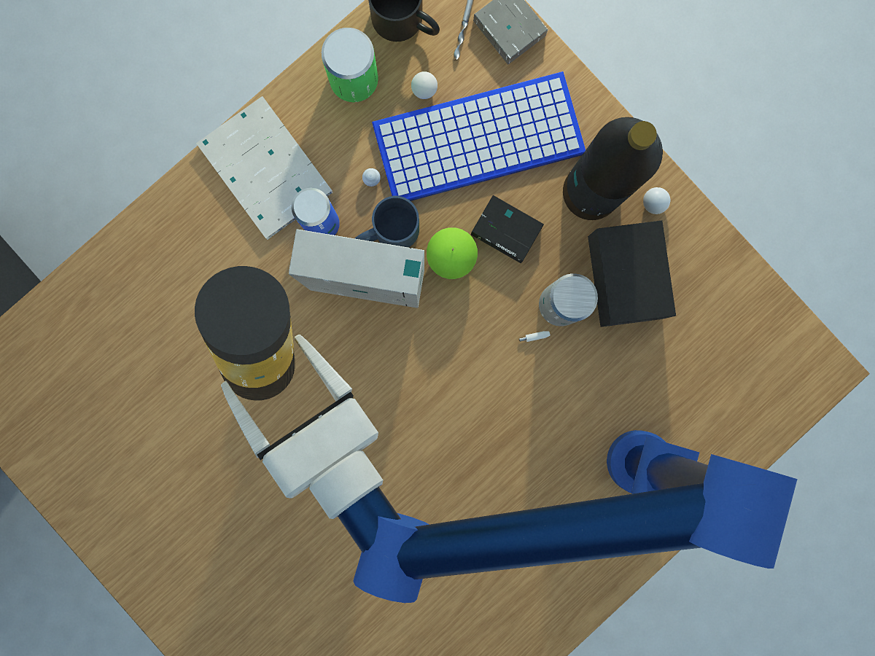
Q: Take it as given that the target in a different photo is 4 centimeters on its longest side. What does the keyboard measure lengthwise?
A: Maybe 30 centimeters.
